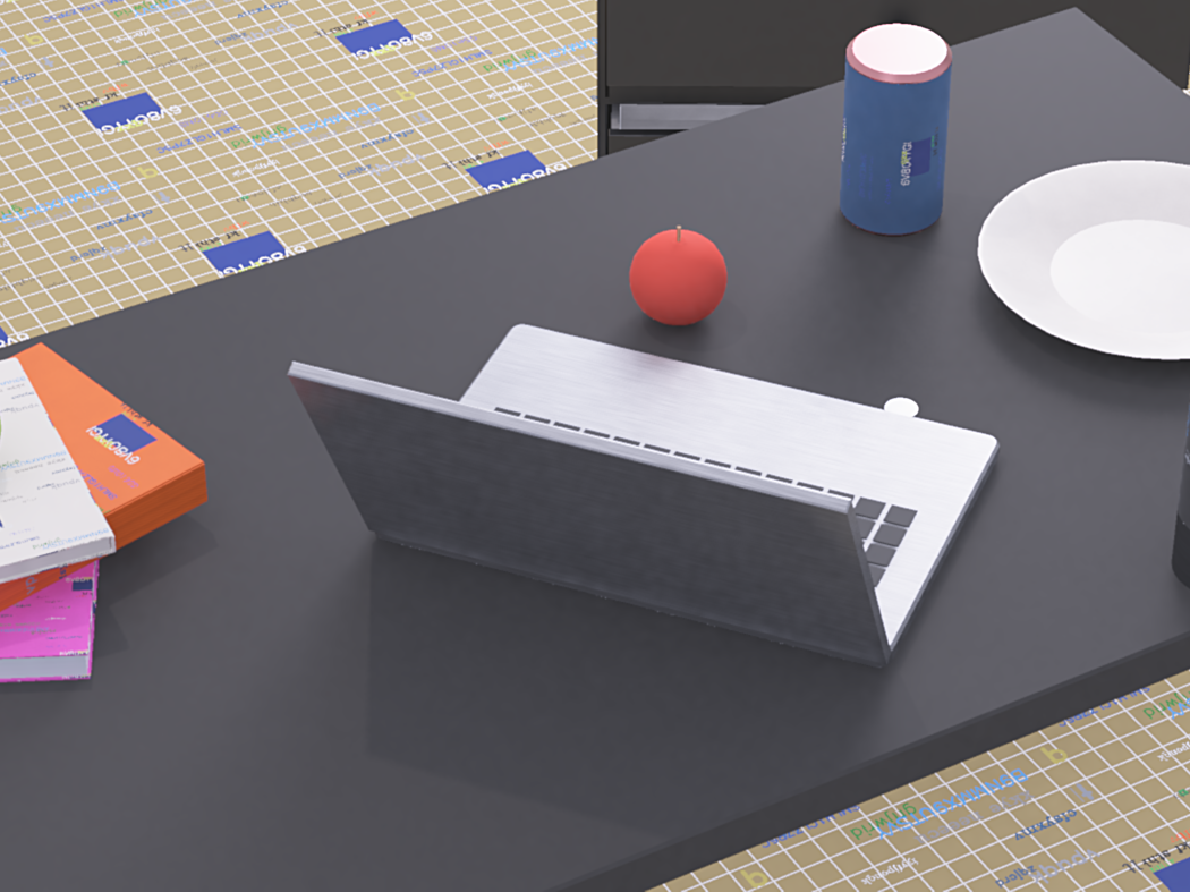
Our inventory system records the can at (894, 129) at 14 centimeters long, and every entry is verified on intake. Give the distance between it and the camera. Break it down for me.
True size = 14.0 cm (as stated)
Opposite edges: (890, 236), (900, 26)
Size in pixels = √((900 − 890)² + (236 − 26)²) = 210 px
Focal length ≈ 3810 px
Distance from the camera = focal length × true size / size in pixels = 3810 × 14.0 / 210 = 254.0 cm
